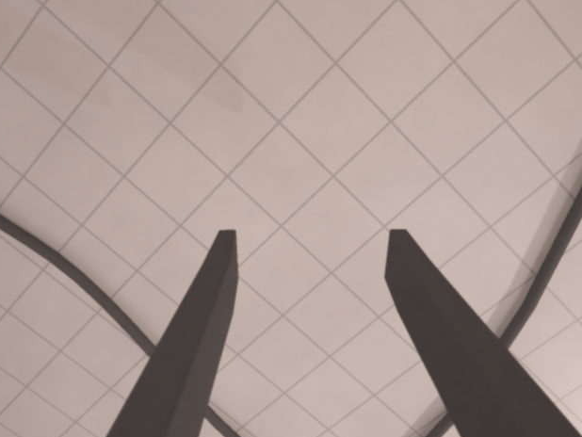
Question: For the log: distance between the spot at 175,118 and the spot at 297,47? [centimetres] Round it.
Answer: Just about 6 cm.

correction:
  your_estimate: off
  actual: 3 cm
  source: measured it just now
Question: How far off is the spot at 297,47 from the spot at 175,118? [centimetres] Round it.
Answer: I get 3 cm.

